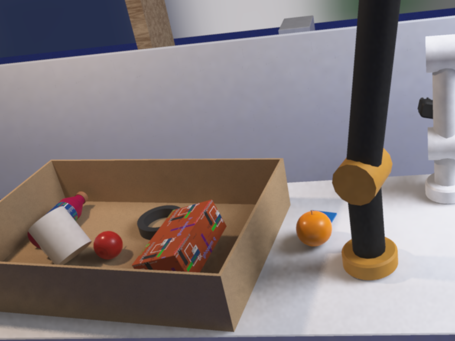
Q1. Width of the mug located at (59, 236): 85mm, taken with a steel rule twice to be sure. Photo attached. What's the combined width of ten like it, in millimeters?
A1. 850mm

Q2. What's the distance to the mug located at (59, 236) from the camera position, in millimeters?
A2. 1153mm

